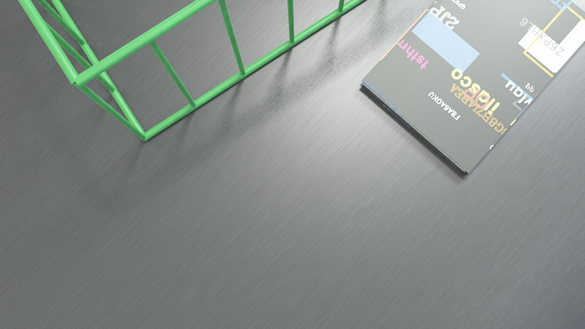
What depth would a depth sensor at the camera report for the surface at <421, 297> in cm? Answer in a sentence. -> It's roughly 60.4cm from the lens.
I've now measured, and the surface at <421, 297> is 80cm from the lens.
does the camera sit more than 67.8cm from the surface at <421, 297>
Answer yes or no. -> yes
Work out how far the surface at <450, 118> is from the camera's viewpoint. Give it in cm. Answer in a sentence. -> That's 80.8cm.
